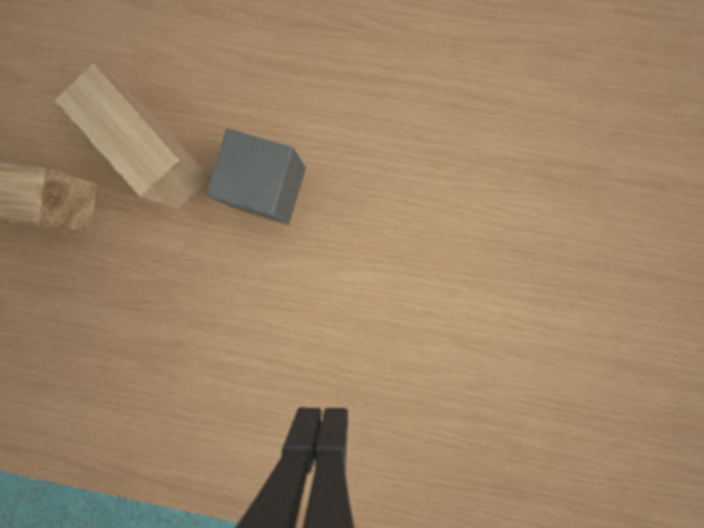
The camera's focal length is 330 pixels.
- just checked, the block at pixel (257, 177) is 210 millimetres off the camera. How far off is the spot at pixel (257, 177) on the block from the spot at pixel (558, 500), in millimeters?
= 316
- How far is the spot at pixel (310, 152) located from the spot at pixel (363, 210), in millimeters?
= 61
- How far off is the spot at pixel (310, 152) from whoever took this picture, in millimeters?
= 255
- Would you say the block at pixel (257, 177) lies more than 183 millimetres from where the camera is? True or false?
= true
